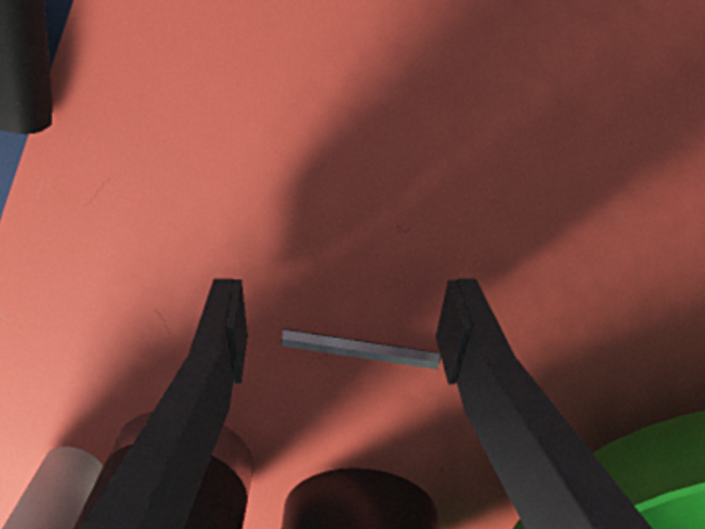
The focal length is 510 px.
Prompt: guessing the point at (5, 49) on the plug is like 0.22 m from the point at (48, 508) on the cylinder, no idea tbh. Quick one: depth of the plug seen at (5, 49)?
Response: 0.11 m

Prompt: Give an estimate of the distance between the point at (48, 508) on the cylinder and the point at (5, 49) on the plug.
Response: 0.167 m

